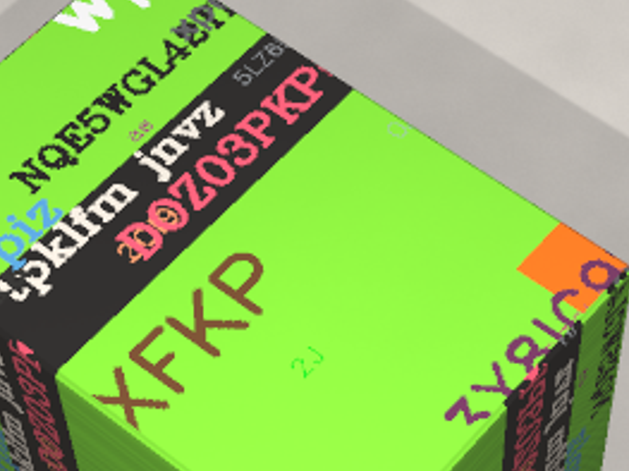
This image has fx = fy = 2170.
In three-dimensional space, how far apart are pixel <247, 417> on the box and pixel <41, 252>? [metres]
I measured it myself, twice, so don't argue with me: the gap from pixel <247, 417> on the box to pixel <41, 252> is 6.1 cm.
0.061 m
